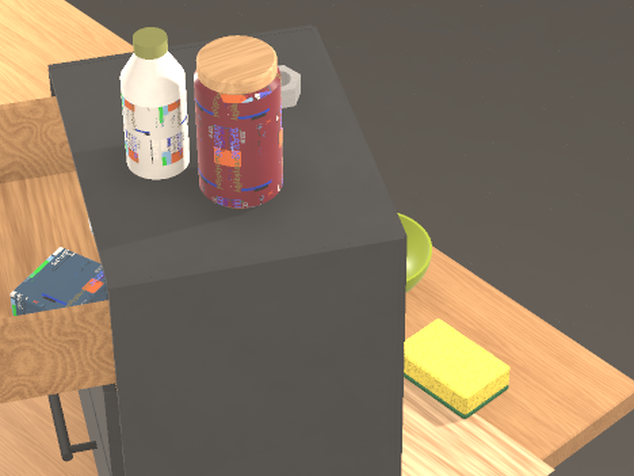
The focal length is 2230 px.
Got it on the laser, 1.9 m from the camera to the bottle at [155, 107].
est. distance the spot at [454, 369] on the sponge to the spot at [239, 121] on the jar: 0.49 m
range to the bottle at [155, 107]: 1.9 m
